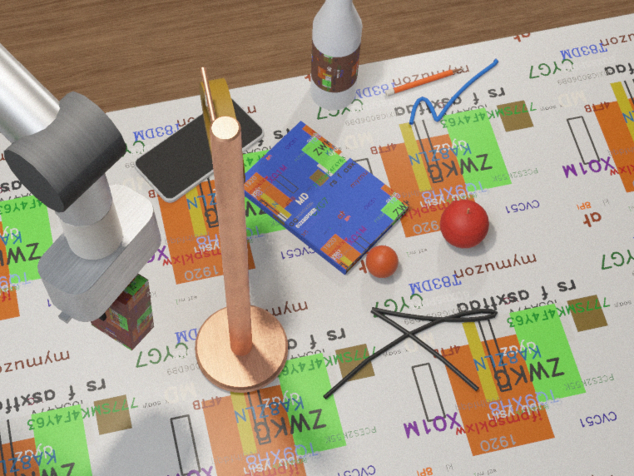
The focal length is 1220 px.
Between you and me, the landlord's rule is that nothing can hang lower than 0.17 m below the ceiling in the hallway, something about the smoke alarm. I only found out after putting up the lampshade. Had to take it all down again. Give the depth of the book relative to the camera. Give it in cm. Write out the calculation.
True size: about 18.3 cm
Edge pixels: (268, 152), (378, 239)
Apparent size = sqrt((378 - 268)^2 + (239 - 152)^2) = 140 px
Distance = focal length * true size / apparent size = 1220 * 18.3 / 140 = 159.5 cm
